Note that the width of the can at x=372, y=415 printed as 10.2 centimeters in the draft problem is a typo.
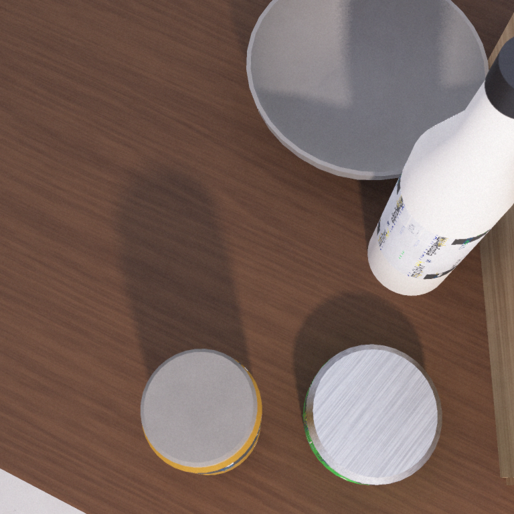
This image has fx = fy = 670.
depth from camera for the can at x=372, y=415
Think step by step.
True span ≈ 8.5 cm
Opposite edges: (303, 414), (442, 414)
Apparent span = 442 − 303 = 139 px
Distance = focal length × true span / apparent span = 670 × 8.5 / 139 = 41.0 cm
